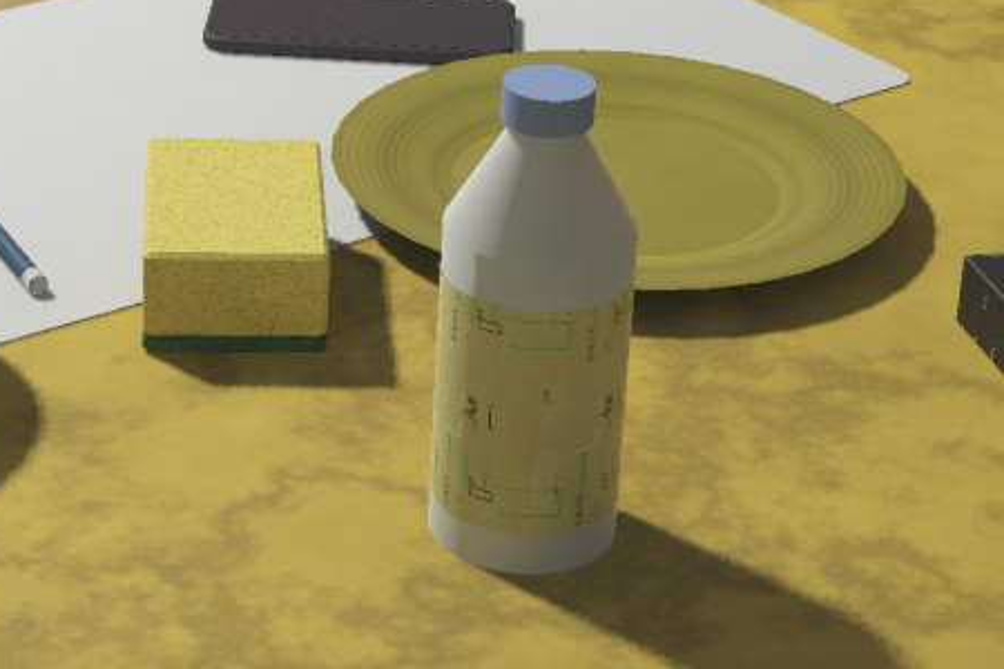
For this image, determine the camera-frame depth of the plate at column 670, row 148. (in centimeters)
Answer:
139.3cm
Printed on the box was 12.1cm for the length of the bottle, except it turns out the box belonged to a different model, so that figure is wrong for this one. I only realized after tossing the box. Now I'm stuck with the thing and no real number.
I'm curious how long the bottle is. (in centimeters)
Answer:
17cm
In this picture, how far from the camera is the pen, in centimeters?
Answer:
128.4cm
